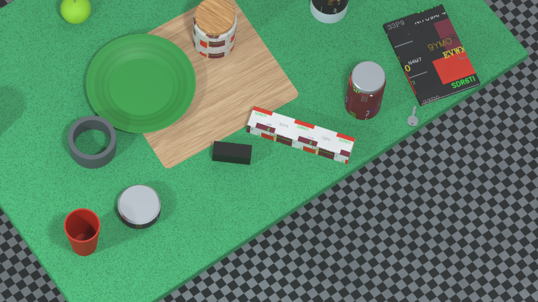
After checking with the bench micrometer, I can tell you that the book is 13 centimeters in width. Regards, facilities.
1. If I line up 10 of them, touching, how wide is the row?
130 centimeters
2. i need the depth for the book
approximately 392 centimeters
